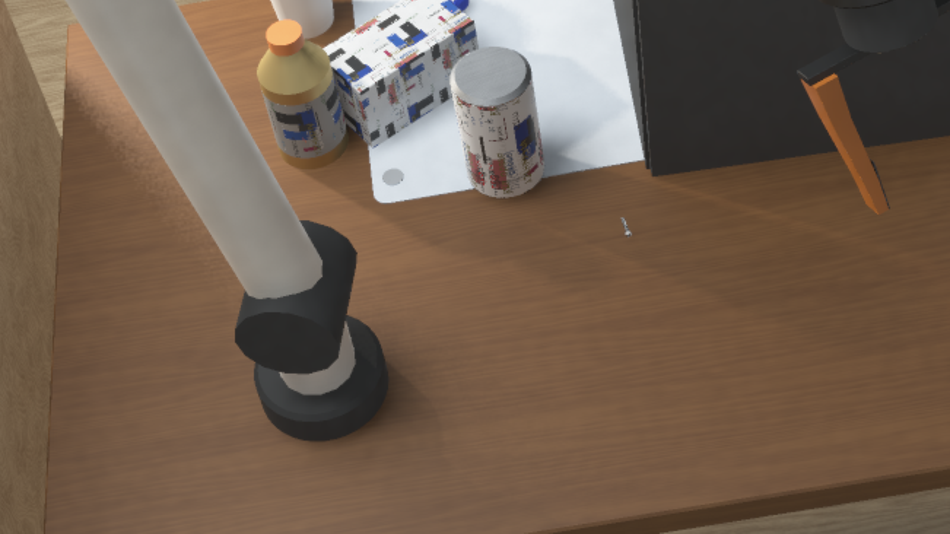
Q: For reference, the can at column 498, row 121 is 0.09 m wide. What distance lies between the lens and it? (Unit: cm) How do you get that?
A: Real size ~ 9.0 cm, as given
Edges: (459, 129), (537, 116)
Size in pixels = sqrt((537 - 459)**2 + (129 - 116)**2) = 79 px
Focal length ~ 1860 px
Depth = focal length * real size / size in pixels = 1860 * 9.0 / 79 = 211.9 cm
